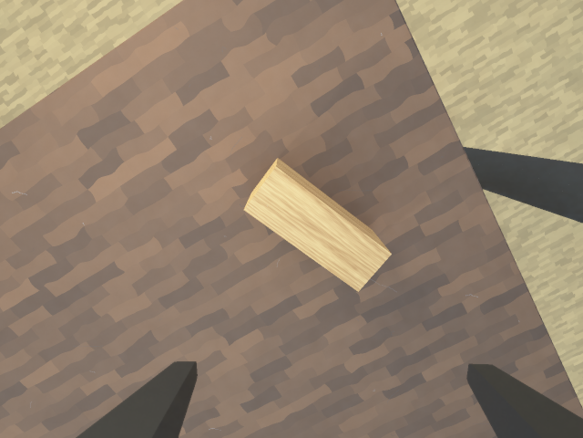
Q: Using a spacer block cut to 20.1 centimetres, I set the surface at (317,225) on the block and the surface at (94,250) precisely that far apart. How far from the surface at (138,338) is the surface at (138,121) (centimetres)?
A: 19.6 centimeters
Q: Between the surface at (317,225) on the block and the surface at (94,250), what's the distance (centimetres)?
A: 20.1 centimeters
